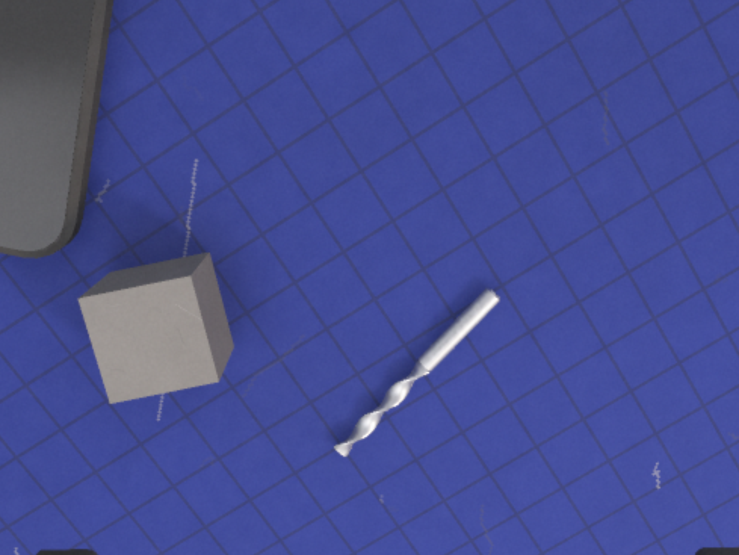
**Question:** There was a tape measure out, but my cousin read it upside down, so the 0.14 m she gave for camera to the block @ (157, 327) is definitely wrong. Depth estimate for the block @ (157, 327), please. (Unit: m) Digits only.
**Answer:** 0.175

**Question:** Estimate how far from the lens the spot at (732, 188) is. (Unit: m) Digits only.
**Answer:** 0.195

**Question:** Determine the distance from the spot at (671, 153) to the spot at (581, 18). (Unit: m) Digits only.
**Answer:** 0.038

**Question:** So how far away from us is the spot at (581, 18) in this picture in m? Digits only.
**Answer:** 0.185

